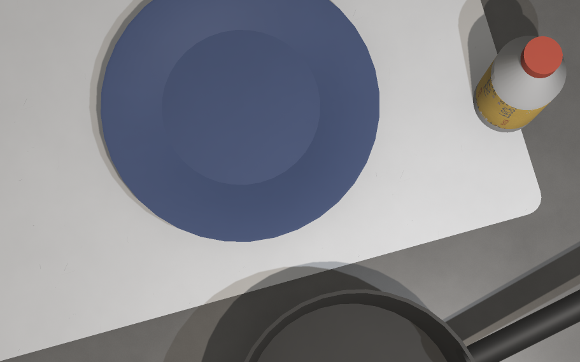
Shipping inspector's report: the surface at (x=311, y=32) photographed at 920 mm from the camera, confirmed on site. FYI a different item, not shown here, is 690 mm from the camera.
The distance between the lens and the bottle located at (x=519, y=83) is 805 mm.
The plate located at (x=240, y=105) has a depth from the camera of 917 mm.
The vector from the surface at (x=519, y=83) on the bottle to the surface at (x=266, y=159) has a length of 222 mm.
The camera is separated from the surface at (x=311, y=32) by 920 mm.
